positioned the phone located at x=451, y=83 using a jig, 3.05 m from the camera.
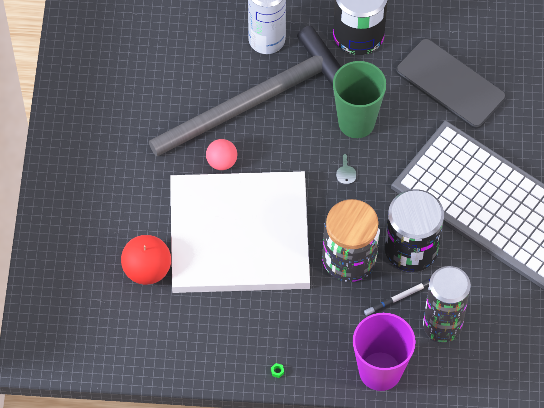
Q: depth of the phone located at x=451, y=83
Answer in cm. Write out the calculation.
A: Depth ~ 305.0 cm (given)
Answer: 305.0 cm
